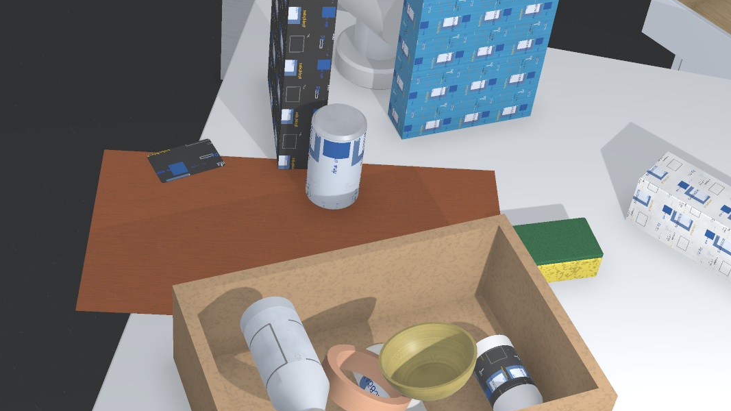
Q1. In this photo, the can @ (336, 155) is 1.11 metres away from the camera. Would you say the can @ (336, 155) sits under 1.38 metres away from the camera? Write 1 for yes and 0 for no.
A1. 1

